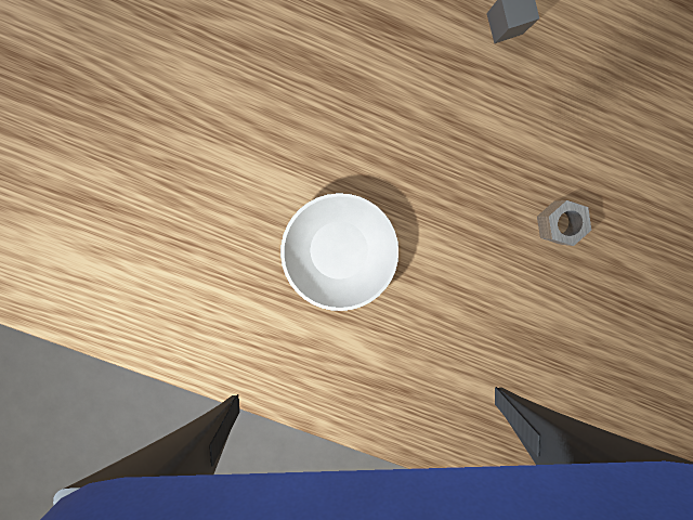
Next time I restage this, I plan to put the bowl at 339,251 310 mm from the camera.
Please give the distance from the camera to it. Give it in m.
0.36 meters.
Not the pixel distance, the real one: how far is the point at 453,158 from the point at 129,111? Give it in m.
0.311 meters.
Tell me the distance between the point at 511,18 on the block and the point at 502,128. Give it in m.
0.09 meters.
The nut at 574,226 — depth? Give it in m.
0.362 meters.
